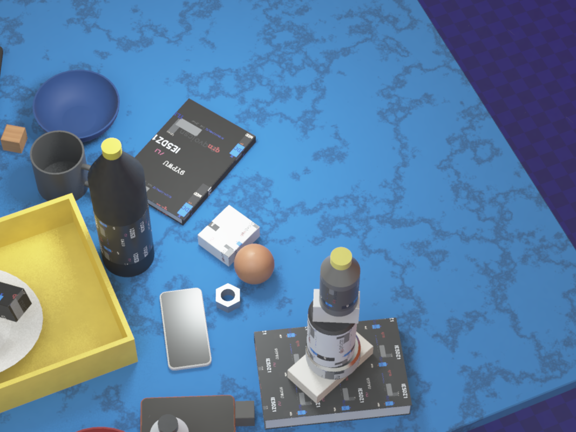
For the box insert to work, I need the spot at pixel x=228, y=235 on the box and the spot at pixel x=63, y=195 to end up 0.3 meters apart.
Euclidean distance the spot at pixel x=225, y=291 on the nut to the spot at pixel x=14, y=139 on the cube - 0.48 meters
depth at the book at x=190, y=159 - 2.64 meters
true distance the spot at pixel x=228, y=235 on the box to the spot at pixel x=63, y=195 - 0.29 meters
